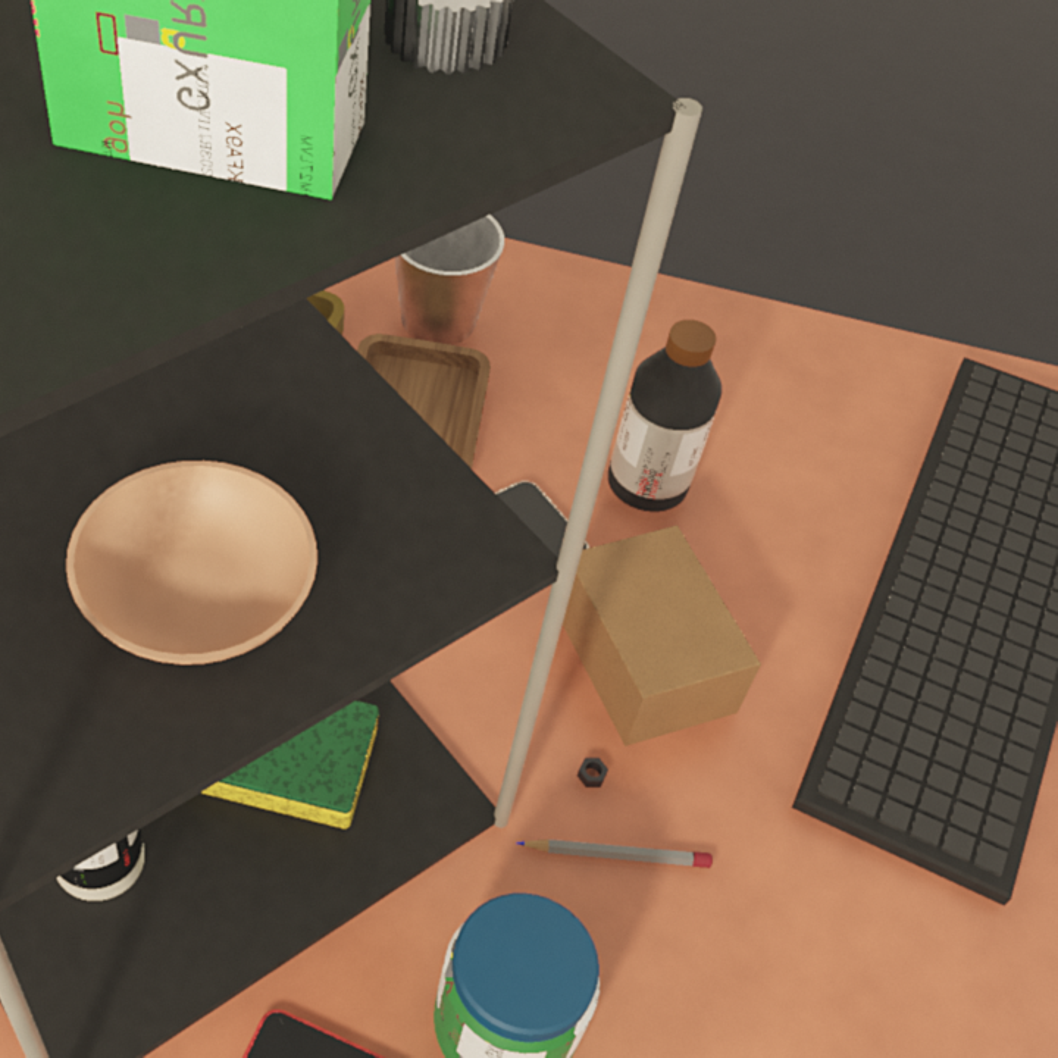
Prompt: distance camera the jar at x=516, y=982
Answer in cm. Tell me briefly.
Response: 70.4 cm from the camera.

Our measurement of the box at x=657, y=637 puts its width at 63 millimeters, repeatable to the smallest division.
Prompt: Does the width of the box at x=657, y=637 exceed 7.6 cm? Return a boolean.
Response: False

